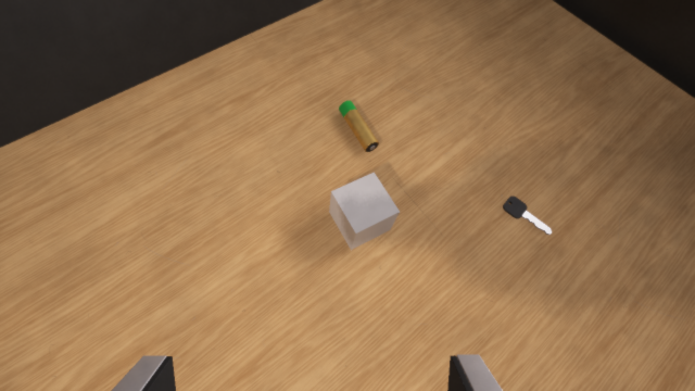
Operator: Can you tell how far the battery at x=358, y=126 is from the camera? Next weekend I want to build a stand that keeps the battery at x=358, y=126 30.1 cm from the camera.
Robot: 41.3 cm.
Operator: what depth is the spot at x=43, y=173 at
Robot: 37.4 cm.
